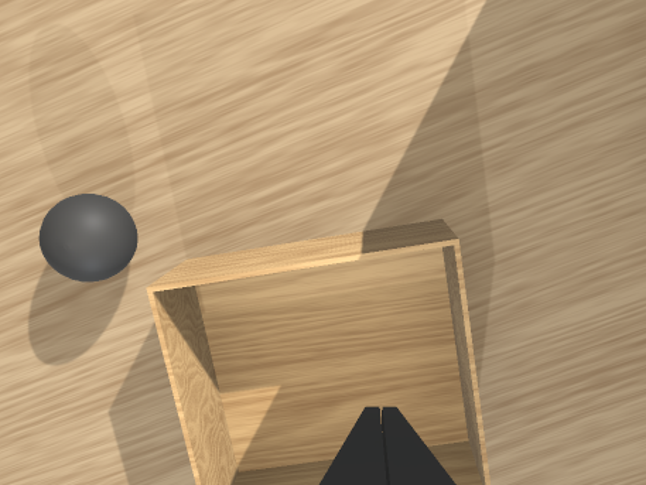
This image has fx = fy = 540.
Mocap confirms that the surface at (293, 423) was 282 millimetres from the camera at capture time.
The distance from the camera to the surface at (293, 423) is 282 millimetres.
